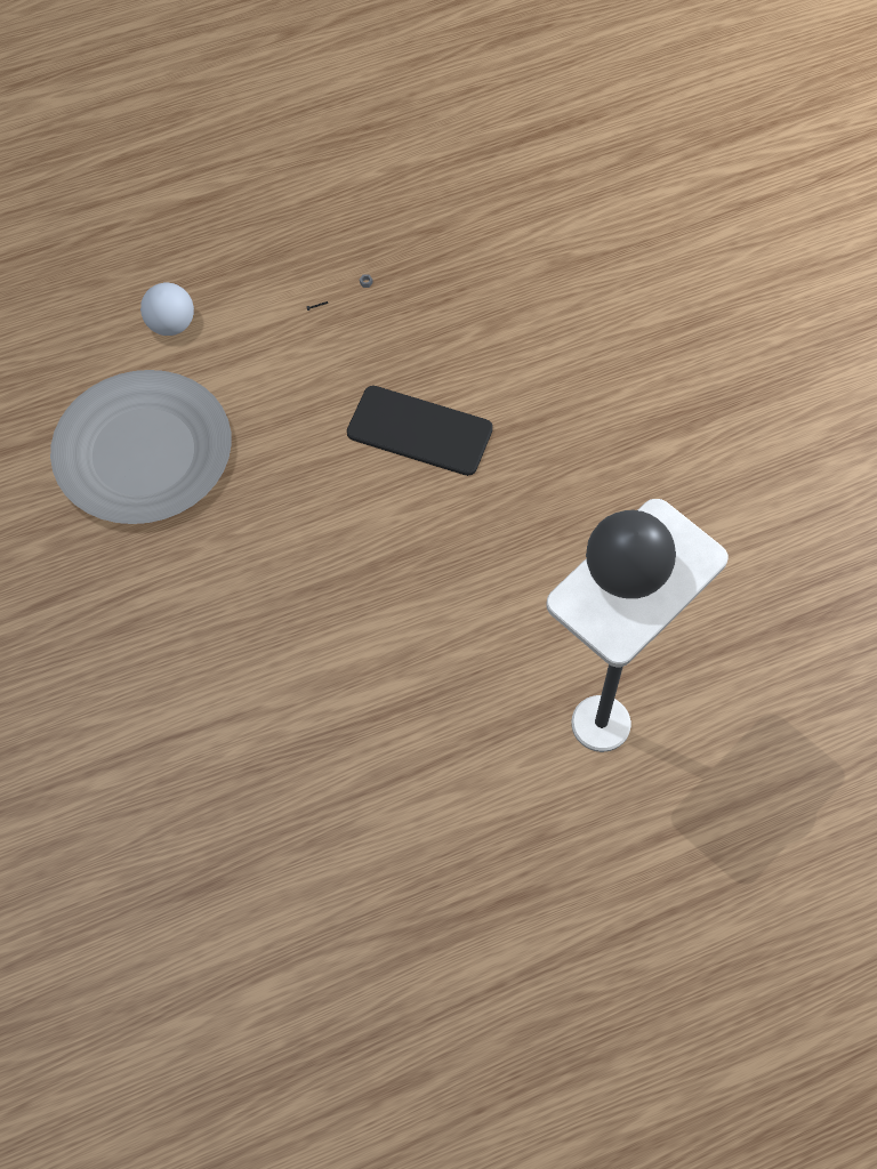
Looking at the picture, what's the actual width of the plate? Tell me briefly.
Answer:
My estimate is 7.4 inches.
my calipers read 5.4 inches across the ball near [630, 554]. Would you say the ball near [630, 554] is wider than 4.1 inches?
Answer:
Yes
